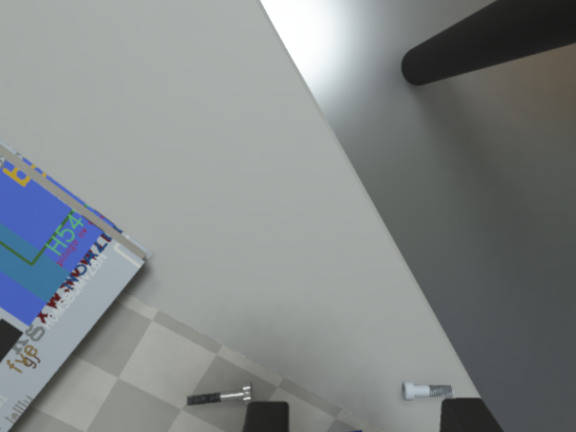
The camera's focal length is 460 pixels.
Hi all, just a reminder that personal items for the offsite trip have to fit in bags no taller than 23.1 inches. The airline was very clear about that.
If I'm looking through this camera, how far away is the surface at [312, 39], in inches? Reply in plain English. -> The camera is 43.1 inches from the surface at [312, 39].
